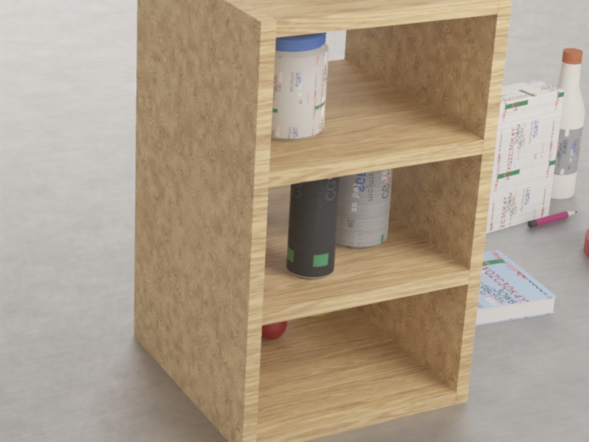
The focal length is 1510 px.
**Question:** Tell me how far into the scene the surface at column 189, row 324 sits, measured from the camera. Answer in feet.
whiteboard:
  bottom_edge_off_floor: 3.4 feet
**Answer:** 5.6 feet or so.

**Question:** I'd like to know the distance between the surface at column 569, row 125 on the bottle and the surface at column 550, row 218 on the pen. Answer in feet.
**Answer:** 0.5 feet

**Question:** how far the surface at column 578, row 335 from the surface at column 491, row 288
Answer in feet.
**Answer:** Roughly 0.4 feet in a straight line.

